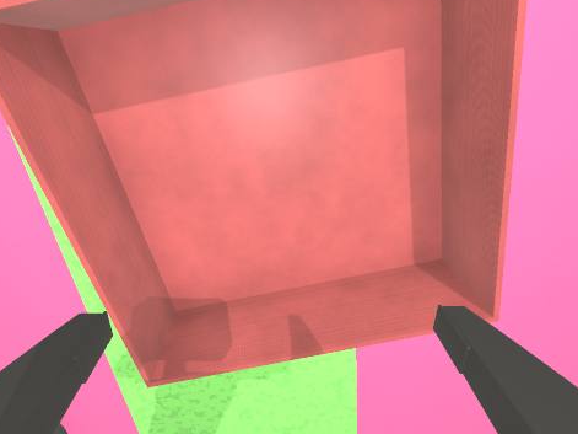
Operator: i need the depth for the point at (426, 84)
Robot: 25.8 centimeters.
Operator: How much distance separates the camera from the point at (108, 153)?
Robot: 26.3 centimeters.
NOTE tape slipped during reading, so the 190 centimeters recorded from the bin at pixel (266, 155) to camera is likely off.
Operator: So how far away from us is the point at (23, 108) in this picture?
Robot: 18.3 centimeters.
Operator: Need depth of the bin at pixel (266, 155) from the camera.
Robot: 27.2 centimeters.
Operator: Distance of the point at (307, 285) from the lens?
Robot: 32.6 centimeters.
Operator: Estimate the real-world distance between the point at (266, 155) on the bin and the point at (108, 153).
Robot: 12.1 centimeters.
